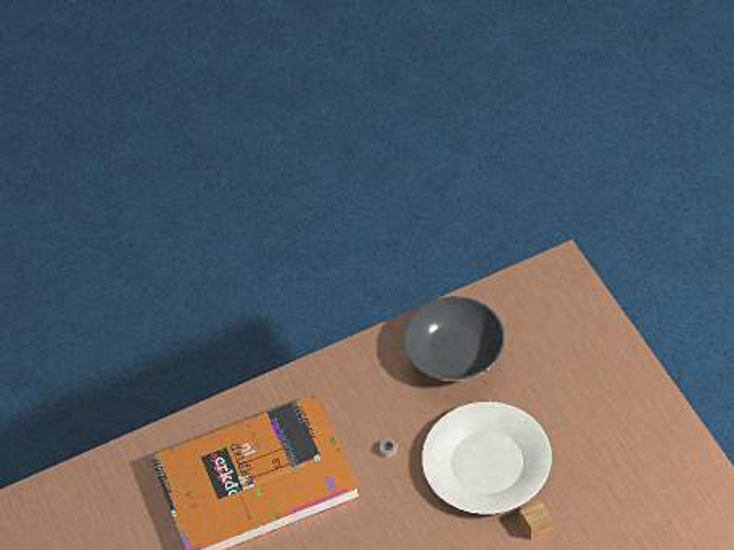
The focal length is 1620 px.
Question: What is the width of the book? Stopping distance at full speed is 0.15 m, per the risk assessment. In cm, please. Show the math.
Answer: Distance from the camera ~ 192.7 cm
Edge pixels: (171, 509), (337, 445)
Apparent size = sqrt((337 - 171)**2 + (509 - 445)**2) = 178 px
Real size = distance from the camera * apparent size / focal length = 192.7 * 178 / 1620 = 21.2 cm
